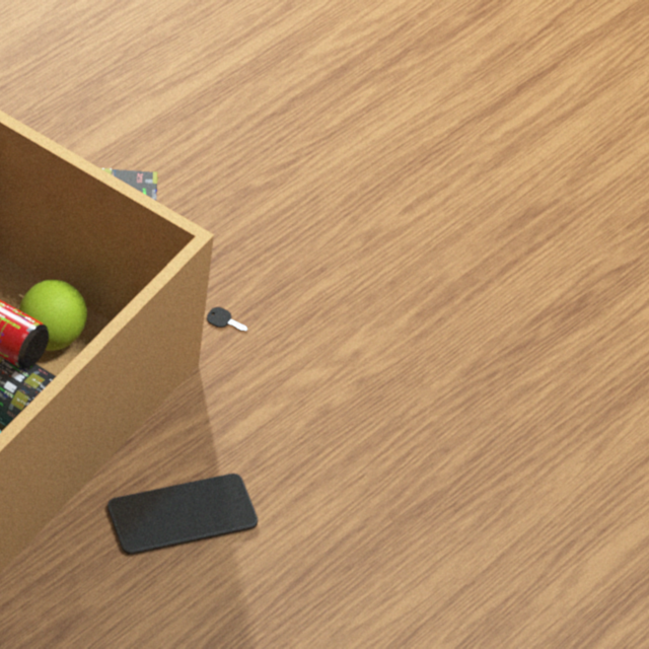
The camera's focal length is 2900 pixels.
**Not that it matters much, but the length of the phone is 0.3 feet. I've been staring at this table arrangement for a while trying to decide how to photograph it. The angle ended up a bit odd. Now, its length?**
0.3 feet

